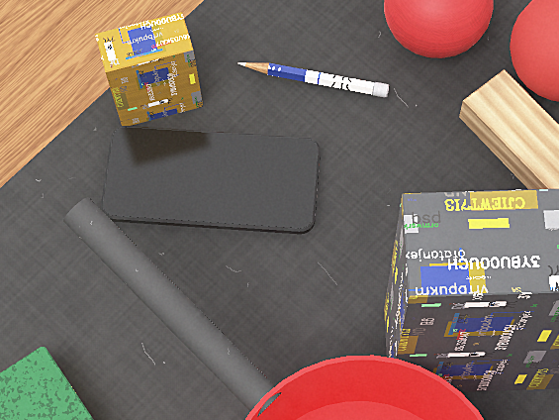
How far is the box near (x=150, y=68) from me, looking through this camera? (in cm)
90.1 cm
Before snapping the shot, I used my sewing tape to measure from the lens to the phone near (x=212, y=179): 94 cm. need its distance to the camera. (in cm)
94 cm
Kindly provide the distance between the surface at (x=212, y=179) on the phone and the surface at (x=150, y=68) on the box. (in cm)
9.4 cm
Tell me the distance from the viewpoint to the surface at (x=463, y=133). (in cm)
95.9 cm
